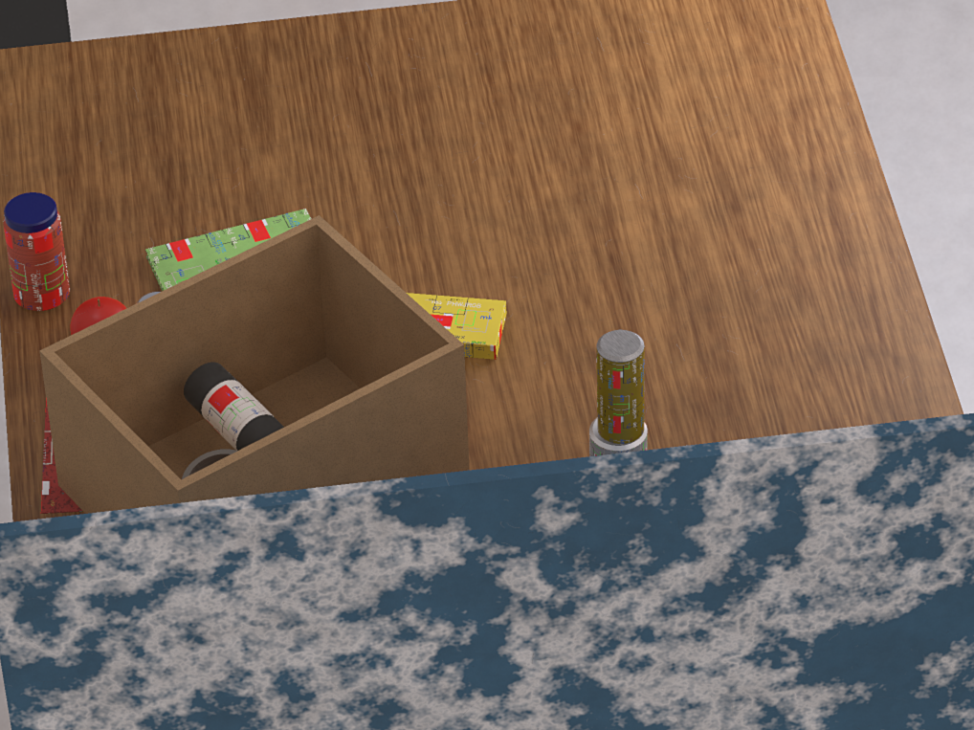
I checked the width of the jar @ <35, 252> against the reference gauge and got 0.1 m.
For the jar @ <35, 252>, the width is 0.1 m.
